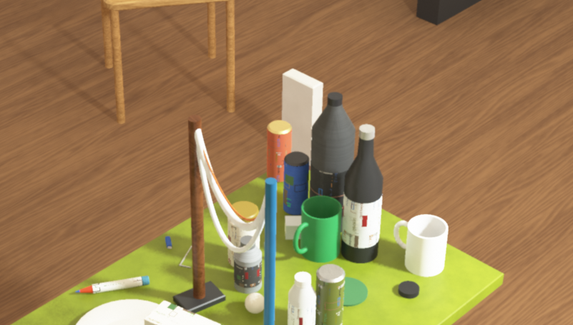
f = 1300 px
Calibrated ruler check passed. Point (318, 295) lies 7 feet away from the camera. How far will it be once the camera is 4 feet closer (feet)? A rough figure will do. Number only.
3
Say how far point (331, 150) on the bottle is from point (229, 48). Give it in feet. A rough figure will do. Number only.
5
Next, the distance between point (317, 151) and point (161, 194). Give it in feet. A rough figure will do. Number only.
4
